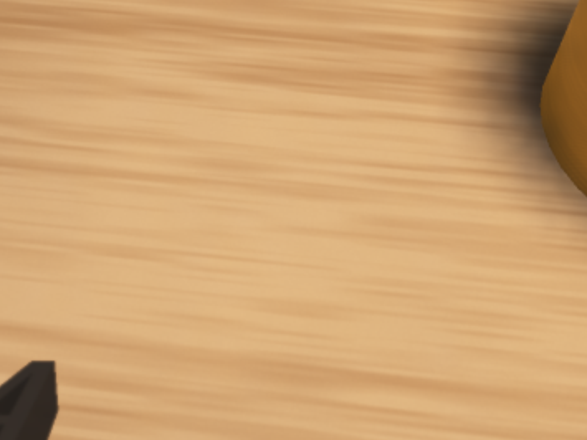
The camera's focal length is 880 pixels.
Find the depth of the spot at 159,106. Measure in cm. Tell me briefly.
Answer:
Approximately 21.4 centimetres.
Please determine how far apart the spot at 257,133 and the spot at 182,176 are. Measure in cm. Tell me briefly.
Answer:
Somewhere around 2.2 centimetres.
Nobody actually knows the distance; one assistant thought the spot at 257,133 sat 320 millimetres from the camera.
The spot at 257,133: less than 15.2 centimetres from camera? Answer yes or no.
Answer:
no
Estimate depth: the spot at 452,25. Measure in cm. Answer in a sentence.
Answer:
It's 23.5 centimetres away.
